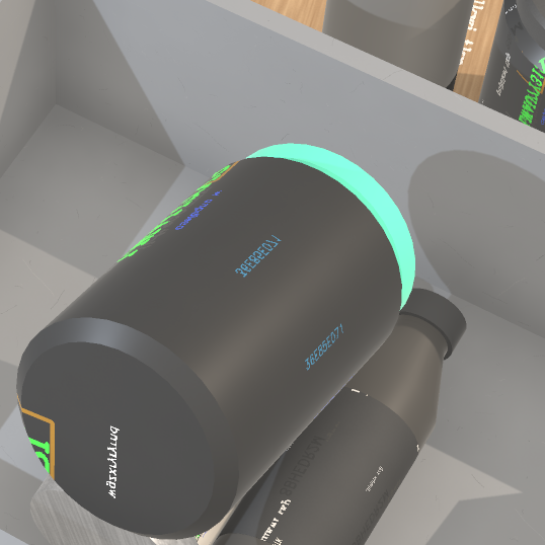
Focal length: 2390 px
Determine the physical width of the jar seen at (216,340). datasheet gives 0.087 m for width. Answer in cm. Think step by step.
Physical size ≈ 8.7 cm (given)
Answer: 8.7 cm
